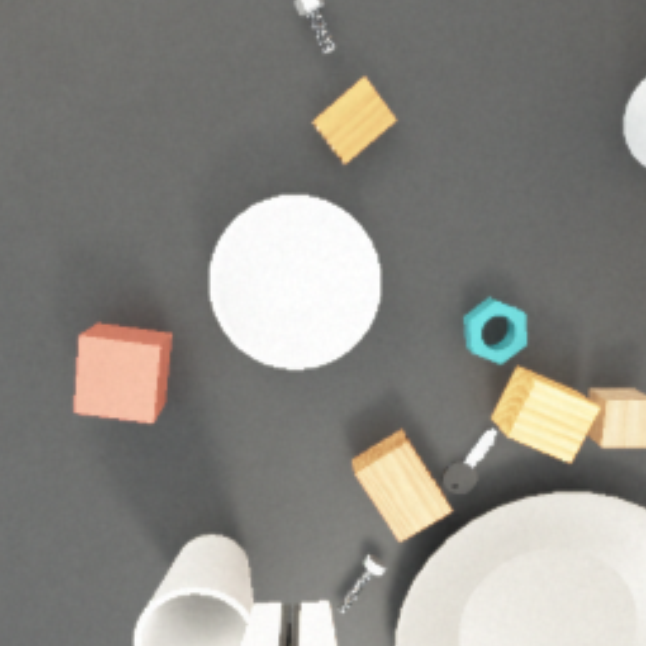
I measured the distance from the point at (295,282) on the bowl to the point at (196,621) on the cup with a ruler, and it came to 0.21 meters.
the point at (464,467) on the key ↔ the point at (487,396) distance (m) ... 0.045
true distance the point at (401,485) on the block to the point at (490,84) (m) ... 0.225
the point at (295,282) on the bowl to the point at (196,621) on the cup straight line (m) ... 0.21
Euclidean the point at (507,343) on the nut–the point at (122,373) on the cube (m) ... 0.216
